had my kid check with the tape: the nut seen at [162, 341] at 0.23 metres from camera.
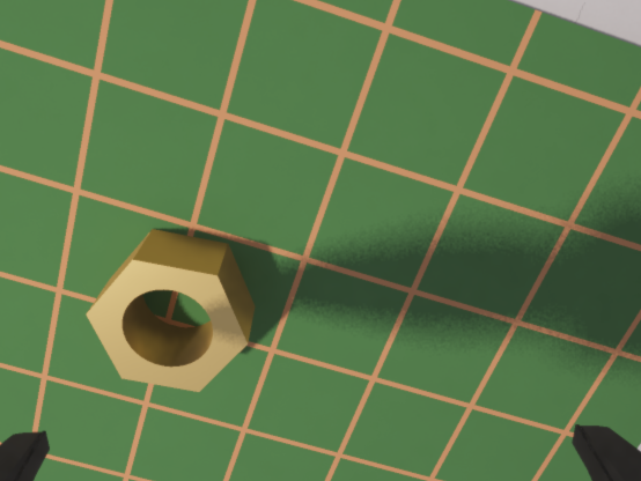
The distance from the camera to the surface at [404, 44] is 0.197 metres.
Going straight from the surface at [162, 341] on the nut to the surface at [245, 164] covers 0.074 metres.
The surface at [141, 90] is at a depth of 0.204 metres.
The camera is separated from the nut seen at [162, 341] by 0.23 metres.
